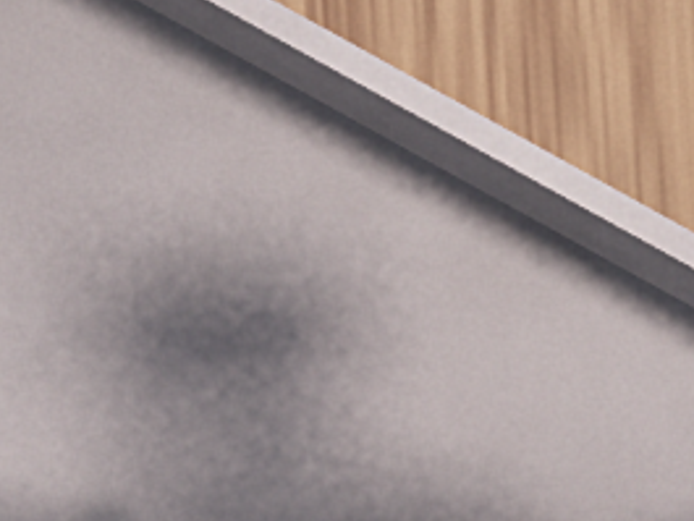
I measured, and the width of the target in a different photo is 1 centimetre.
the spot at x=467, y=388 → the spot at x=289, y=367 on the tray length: 3.5 centimetres
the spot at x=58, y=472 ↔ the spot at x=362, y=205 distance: 7.8 centimetres
